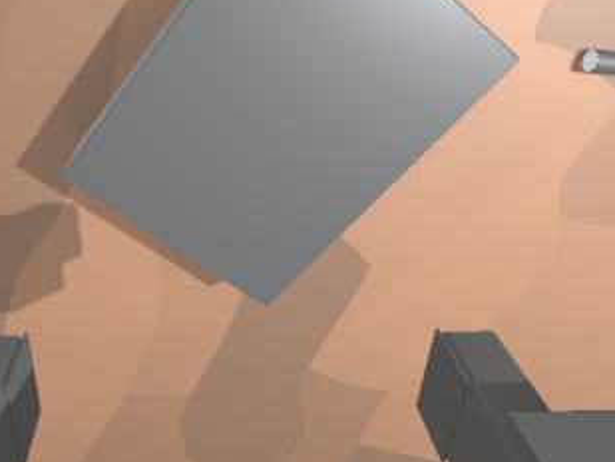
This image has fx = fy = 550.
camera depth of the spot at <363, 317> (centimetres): 33.7
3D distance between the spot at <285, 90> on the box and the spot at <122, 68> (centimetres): 8
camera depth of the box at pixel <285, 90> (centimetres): 21.7
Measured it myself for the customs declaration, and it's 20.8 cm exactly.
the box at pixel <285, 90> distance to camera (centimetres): 20.8
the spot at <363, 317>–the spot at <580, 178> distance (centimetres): 12.7
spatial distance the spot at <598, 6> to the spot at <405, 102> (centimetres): 10
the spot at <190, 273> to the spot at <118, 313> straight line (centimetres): 4.8
